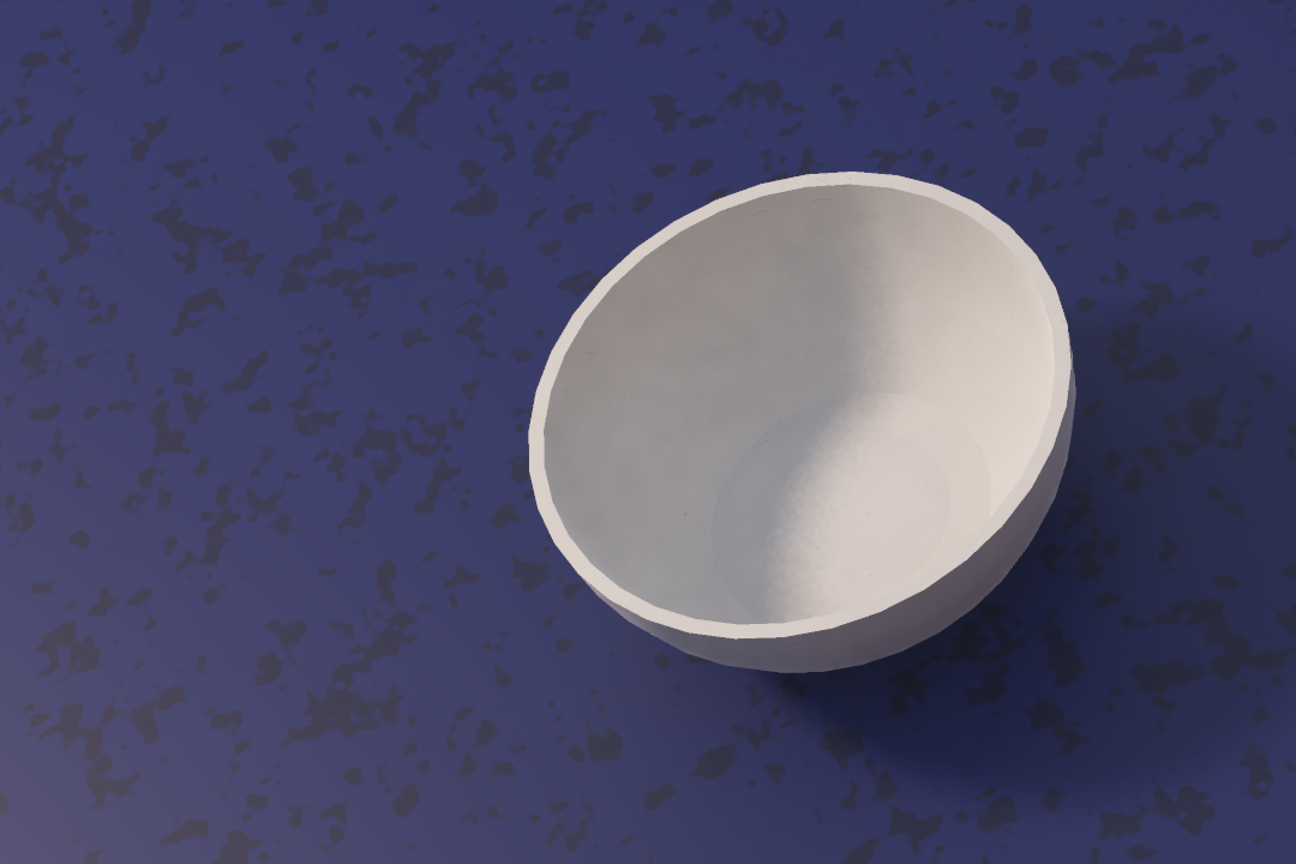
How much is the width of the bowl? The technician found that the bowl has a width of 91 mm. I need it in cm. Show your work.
True size ≈ 9.1 cm (as stated)
So the width is 9.1 cm.
